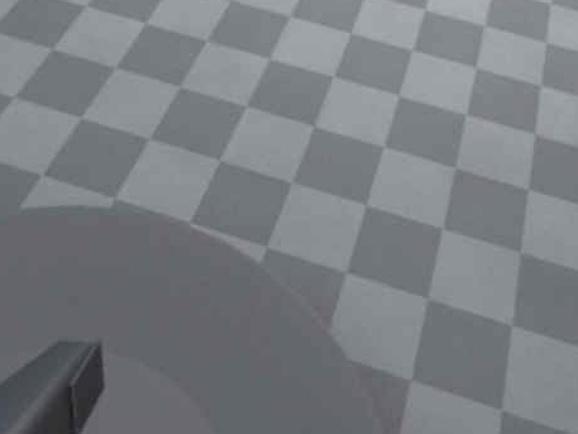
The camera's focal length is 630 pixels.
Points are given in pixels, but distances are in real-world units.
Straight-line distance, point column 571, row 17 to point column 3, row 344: 34.5 cm.
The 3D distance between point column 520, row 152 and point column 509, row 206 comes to 3.5 cm.
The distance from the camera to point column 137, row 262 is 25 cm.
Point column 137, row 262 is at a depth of 25 cm.
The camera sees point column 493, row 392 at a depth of 25.1 cm.
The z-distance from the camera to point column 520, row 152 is 31.3 cm.
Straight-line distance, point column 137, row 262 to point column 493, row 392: 14.8 cm.
